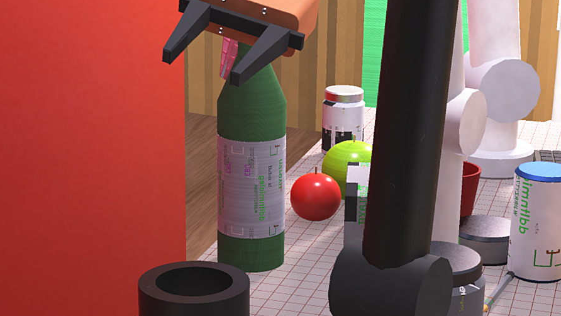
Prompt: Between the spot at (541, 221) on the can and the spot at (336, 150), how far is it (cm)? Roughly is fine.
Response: I get 35 cm.

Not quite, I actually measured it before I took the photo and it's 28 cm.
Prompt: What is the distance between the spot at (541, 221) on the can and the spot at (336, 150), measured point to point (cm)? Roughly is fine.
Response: I get 28 cm.

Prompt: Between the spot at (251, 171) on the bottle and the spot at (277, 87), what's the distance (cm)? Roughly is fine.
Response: It comes to 8 cm.

